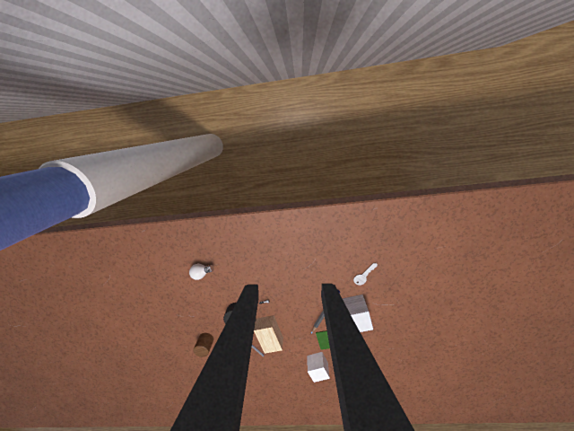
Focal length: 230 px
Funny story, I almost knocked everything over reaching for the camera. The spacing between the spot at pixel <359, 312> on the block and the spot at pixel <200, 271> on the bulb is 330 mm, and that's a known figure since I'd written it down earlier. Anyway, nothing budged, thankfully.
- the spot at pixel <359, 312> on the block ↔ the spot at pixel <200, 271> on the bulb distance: 330 mm
